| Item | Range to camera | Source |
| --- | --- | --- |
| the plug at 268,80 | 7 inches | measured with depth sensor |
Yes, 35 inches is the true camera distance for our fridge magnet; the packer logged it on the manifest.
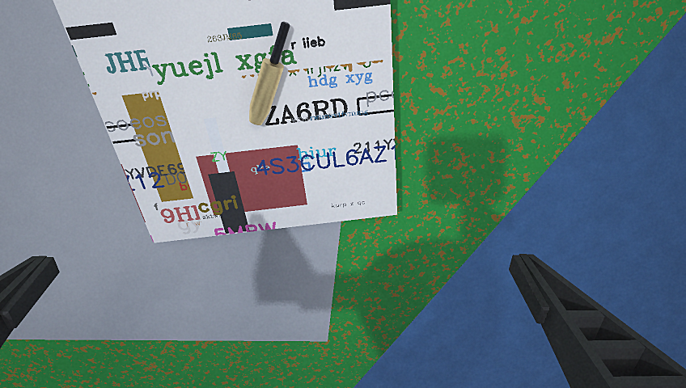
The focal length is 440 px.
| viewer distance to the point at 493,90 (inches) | 9 |
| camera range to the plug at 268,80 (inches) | 7 |
